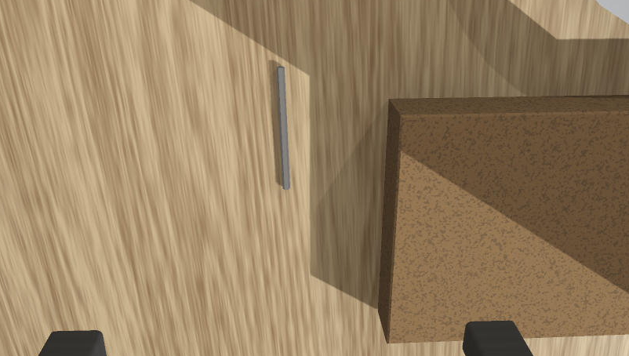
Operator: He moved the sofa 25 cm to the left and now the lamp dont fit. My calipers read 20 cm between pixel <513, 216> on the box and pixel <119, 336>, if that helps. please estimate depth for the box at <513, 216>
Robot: 23.9 cm
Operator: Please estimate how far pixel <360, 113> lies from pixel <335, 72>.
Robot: 2.1 cm
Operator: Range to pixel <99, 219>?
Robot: 25.8 cm
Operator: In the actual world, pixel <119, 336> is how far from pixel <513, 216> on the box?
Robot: 20 cm
